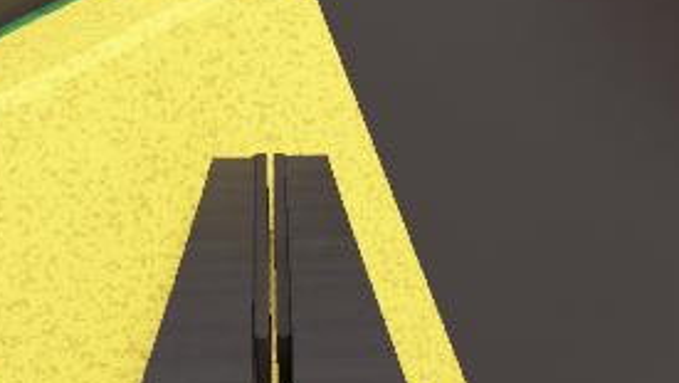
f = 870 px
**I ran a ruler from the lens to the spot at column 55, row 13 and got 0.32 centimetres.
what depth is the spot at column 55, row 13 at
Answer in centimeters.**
It looks closer to 14.2 centimetres, so I'd double-check that 0.32 centimetres.

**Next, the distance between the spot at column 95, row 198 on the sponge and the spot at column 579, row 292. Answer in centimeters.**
Roughly 14.9 centimetres.

